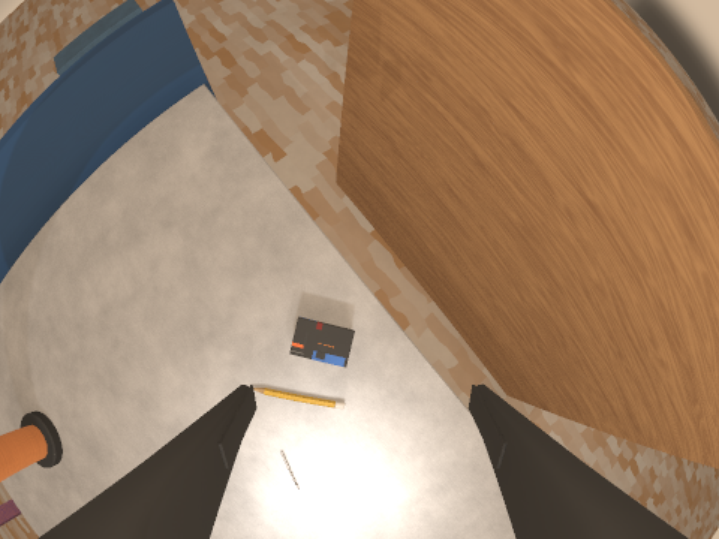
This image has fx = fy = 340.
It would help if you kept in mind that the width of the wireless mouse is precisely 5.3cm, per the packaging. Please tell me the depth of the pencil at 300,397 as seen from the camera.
35.7cm
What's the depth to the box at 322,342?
33.7cm
